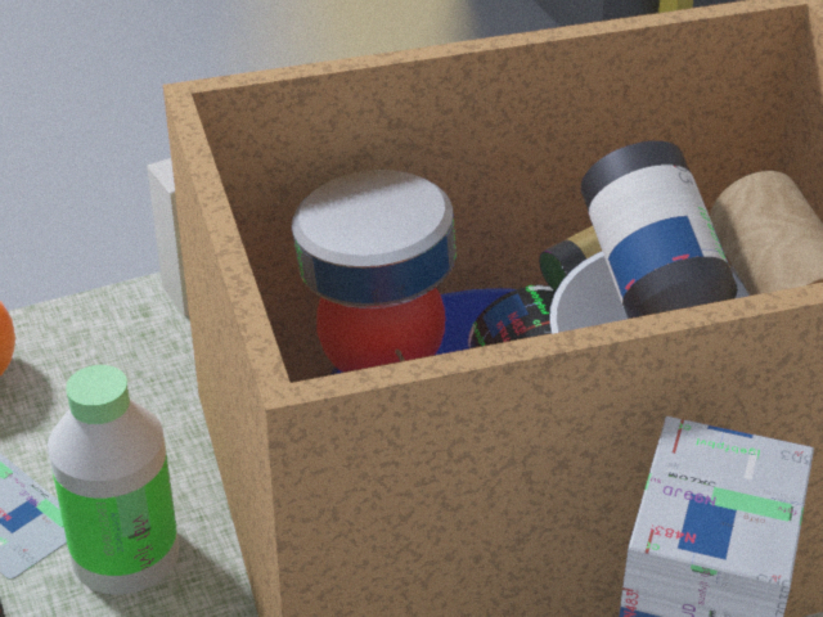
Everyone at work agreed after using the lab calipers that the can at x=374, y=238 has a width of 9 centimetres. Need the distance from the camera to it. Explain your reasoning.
Real size ≈ 9.0 cm (your figure)
Edge pixels: (296, 250), (453, 228)
Apparent size = √((453 - 296)² + (250 - 228)²) = 159 px
Focal length ≈ 1530 px
Distance = focal length · real size / apparent size = 1530 · 9.0 / 159 = 86.6 cm
